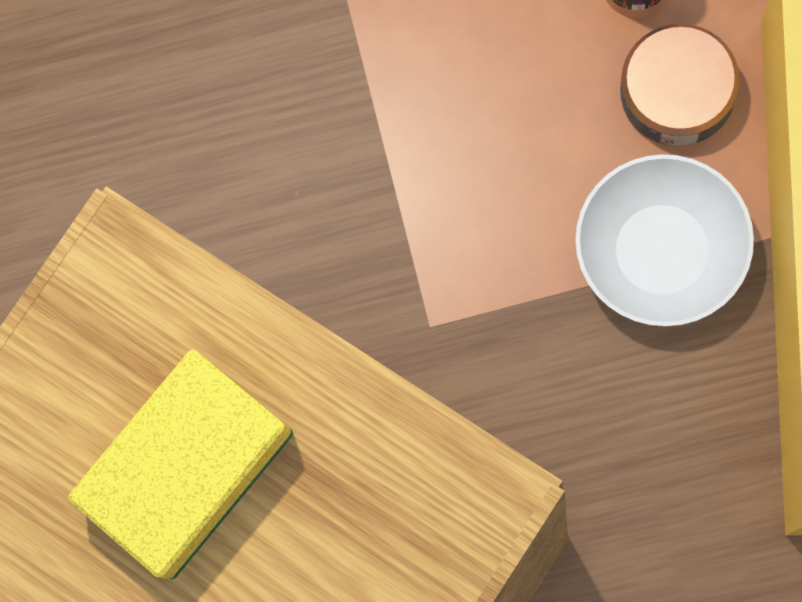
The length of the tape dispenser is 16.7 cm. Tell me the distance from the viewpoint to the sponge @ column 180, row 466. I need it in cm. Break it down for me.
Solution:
Real size ≈ 9.3 cm
Opposite edges: (116, 543), (244, 390)
Apparent size = √((244 - 116)² + (543 - 390)²) = 199 px
Focal length ≈ 1670 px
Depth = focal length × real size / apparent size = 1670 × 9.3 / 199 = 78.0 cm
